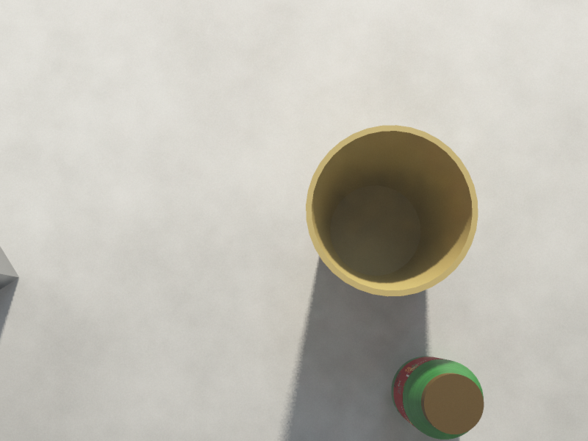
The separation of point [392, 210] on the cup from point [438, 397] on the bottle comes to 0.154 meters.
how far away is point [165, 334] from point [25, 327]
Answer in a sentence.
It comes to 0.086 meters.
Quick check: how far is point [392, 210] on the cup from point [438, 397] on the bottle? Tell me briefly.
0.154 meters
